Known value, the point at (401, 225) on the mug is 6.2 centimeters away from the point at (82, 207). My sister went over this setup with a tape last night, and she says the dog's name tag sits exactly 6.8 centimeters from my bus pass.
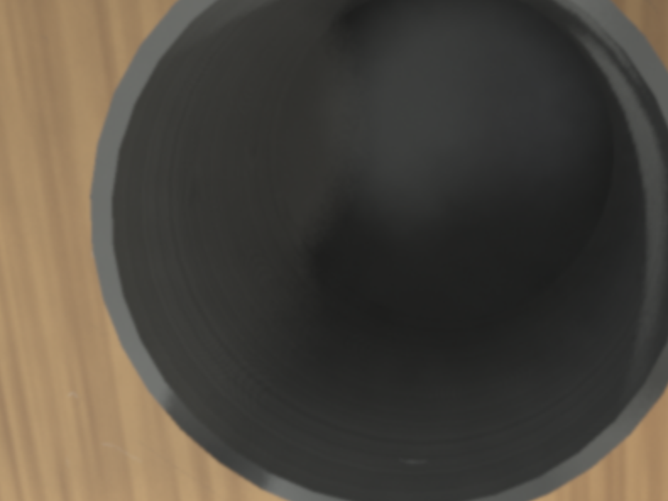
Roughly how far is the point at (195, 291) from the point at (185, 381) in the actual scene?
1.6 centimeters

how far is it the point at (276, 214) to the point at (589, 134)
5.7 centimeters

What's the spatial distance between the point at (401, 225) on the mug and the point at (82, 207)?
6.2 centimeters

